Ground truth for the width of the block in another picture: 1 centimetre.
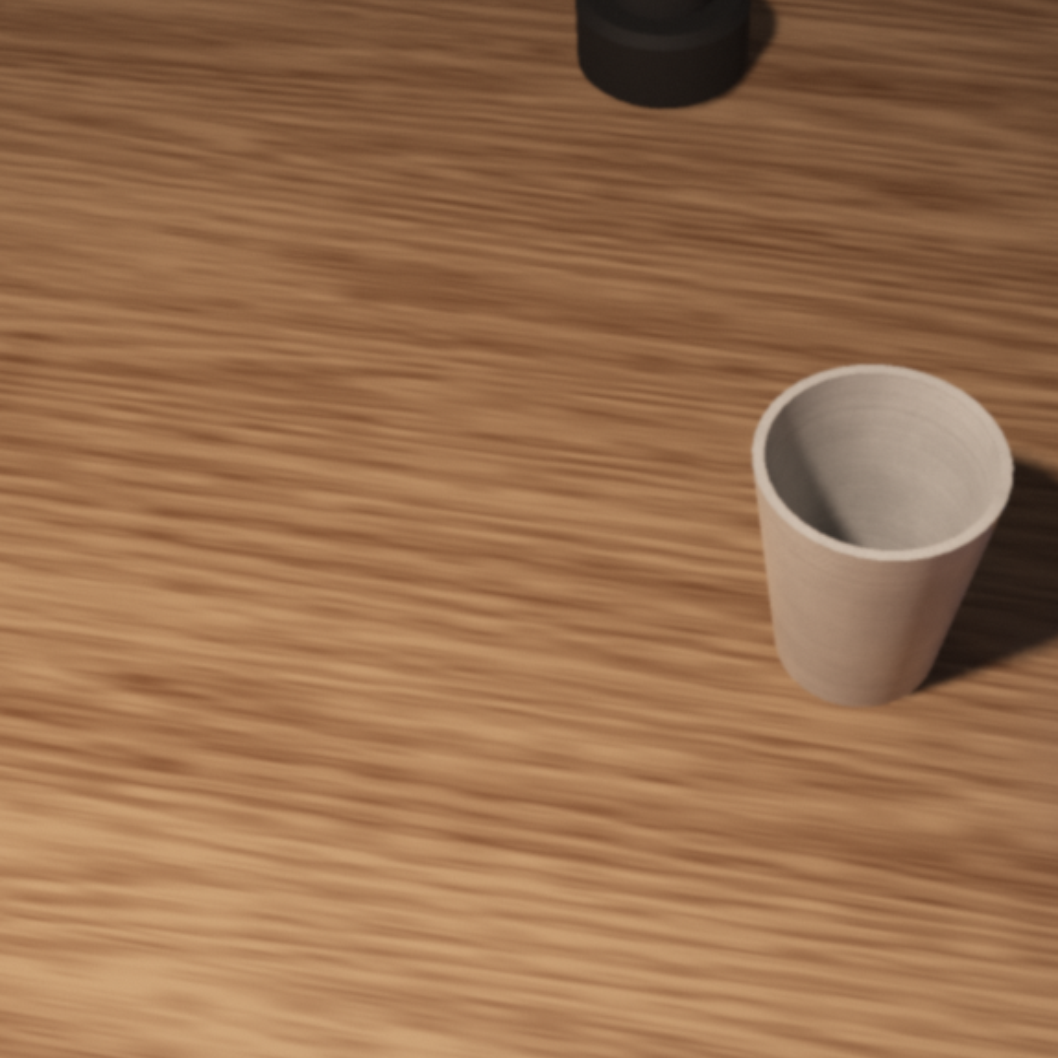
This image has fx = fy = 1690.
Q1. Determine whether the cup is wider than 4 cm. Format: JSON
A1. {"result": true}

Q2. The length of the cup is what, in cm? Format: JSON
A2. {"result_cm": 9.4}

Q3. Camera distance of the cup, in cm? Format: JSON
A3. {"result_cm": 49}

